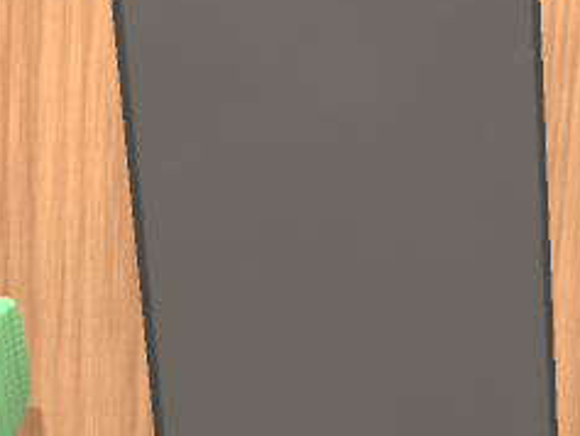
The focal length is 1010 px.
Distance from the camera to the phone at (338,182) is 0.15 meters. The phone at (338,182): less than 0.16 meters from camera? yes
